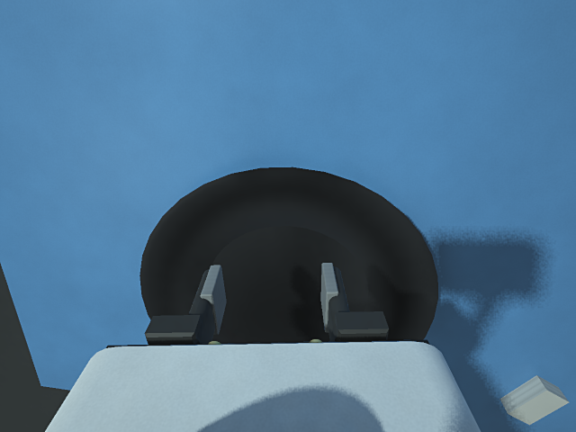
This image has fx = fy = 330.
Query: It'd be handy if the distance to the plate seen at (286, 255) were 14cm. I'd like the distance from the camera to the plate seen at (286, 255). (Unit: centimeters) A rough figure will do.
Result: 23cm
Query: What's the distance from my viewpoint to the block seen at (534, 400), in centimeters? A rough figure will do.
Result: 27cm
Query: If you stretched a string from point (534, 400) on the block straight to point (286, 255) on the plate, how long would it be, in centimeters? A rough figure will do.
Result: 24cm
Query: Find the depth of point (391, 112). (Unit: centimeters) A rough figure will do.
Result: 19cm
